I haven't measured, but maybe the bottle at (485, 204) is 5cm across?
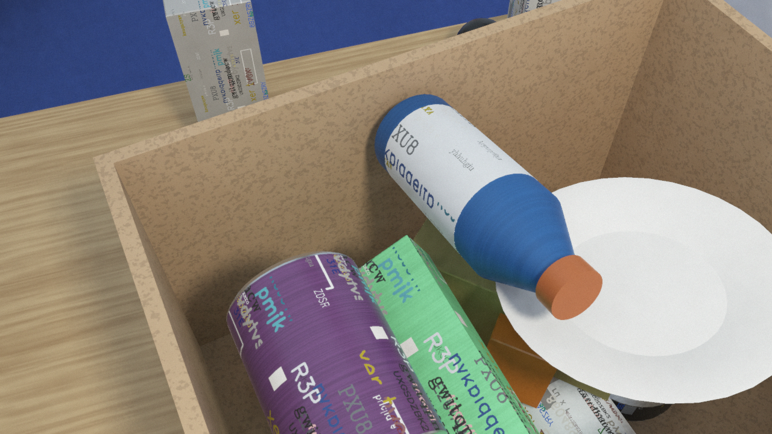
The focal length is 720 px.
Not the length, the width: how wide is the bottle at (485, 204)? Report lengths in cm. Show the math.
Distance ≈ 38.2 cm
Endpoints: (452, 245), (526, 171)
Size in pixels = √((526 − 452)² + (245 − 171)²) = 105 px
Physical size = distance × size in pixels / focal length = 38.2 × 105 / 720 = 5.6 cm
